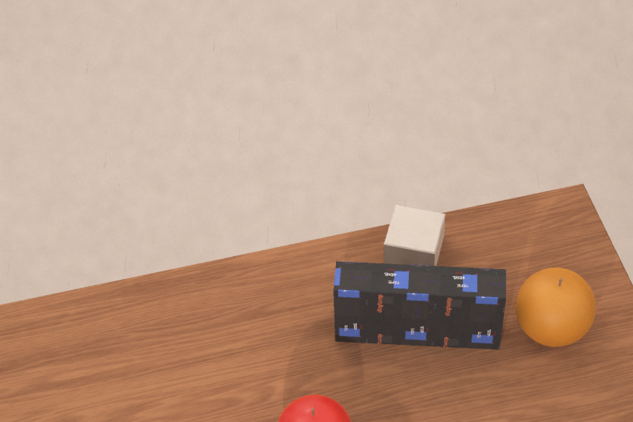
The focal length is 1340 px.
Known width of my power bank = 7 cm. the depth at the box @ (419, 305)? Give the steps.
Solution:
True size ≈ 16.8 cm
Edges: (334, 301), (504, 309)
Size in the image = sqrt((504 - 334)^2 + (309 - 301)^2) = 170 px
Depth = focal length * true size / size in the image = 1340 * 16.8 / 170 = 132.4 cm
